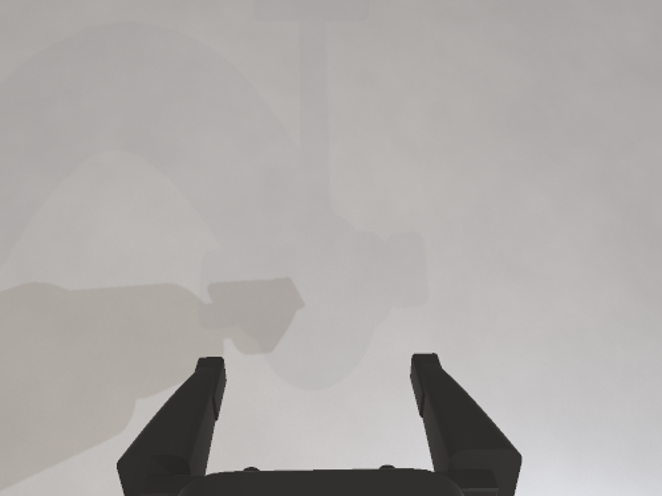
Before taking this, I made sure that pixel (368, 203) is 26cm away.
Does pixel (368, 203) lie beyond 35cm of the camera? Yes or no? no
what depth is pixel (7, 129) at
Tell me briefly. The camera sees pixel (7, 129) at a depth of 24.6cm.
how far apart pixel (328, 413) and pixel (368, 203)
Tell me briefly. Going straight from pixel (328, 413) to pixel (368, 203) covers 10.6cm.
